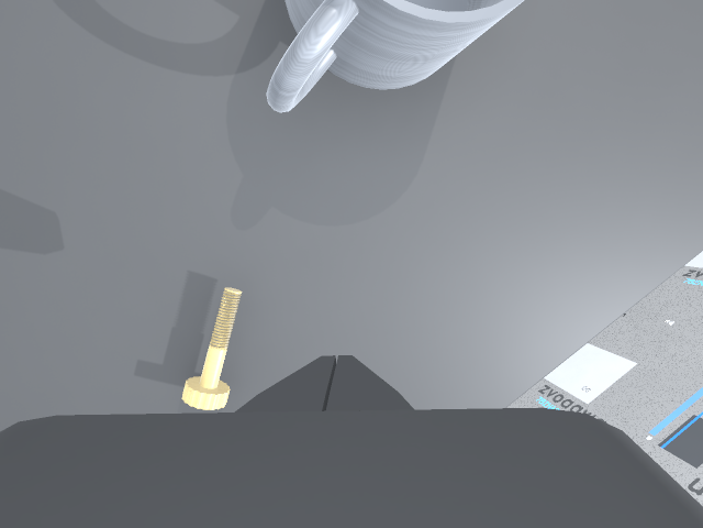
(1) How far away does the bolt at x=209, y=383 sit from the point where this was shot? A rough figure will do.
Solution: 20 centimetres.
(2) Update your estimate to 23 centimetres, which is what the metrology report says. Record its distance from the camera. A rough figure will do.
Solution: 23 centimetres.
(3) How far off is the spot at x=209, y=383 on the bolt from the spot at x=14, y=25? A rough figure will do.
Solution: 19 centimetres.
